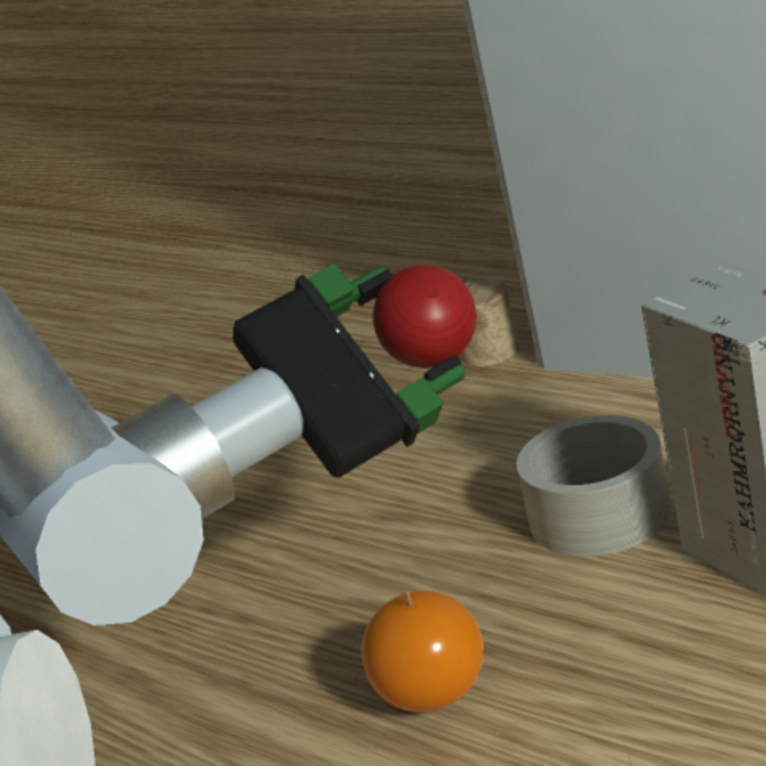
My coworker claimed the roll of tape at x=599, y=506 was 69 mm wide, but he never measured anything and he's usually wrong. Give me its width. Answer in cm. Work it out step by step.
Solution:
Distance from the camera ≈ 98.6 cm
Opposite edges: (523, 500), (664, 472)
Size in the image = √((664 - 523)² + (500 - 472)²) = 144 px
Focal length ≈ 1570 px
Physical size = distance from the camera × size in the image / focal length = 98.6 × 144 / 1570 = 9.0 cm
